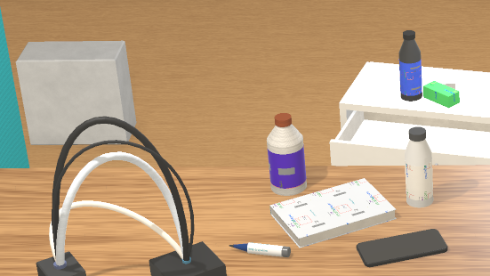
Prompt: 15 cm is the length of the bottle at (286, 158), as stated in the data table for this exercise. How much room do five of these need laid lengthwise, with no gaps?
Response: 75 cm.

